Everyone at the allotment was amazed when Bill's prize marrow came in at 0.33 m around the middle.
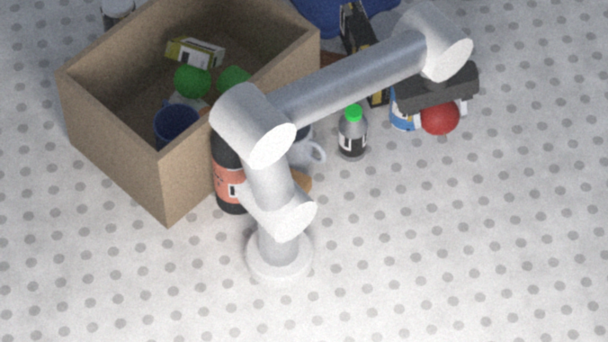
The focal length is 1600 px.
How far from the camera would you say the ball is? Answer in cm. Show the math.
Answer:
Real span ~ 6.4 cm
Endpoints: (174, 77), (209, 87)
Span in the image = sqrt((209 - 174)**2 + (87 - 77)**2) = 36 px
Depth = focal length * real span / span in the image = 1600 * 6.4 / 36 = 284.4 cm
